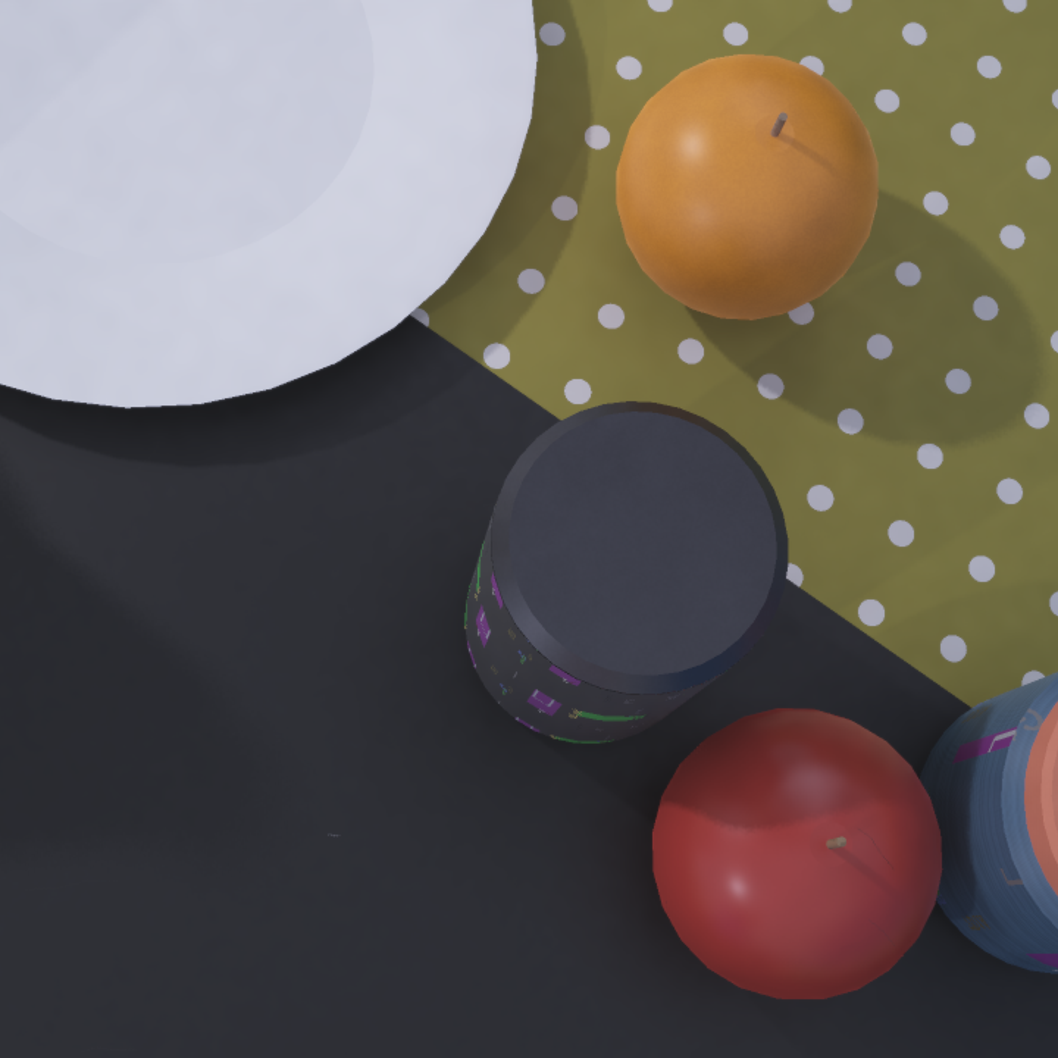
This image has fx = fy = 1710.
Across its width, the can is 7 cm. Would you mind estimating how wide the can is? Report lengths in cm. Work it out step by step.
Actual size = 7.0 cm, as given
No estimate is needed, so the answer is 7.0 cm.
